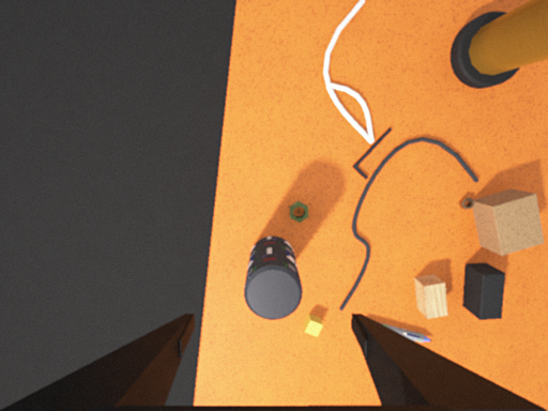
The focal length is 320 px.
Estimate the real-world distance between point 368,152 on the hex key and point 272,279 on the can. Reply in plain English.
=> The distance from point 368,152 on the hex key to point 272,279 on the can is 9 inches.
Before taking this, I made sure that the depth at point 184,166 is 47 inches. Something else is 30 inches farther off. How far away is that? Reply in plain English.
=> That comes to 77 inches.
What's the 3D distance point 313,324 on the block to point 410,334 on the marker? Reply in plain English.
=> The vector from point 313,324 on the block to point 410,334 on the marker has a length of 6 inches.
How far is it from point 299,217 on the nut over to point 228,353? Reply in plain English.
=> Between point 299,217 on the nut and point 228,353, the distance is 10 inches.
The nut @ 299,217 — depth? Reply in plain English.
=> The camera sees the nut @ 299,217 at a depth of 18 inches.
